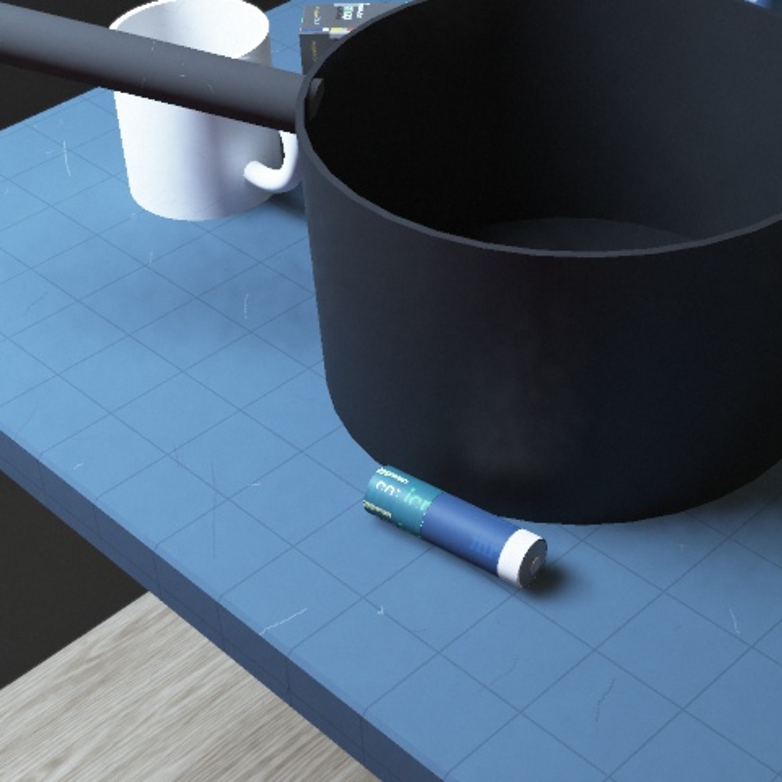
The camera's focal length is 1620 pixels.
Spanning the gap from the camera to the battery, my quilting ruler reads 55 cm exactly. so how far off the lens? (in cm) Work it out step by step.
Distance ≈ 55.0 cm (given)
So the depth is 55.0 cm.
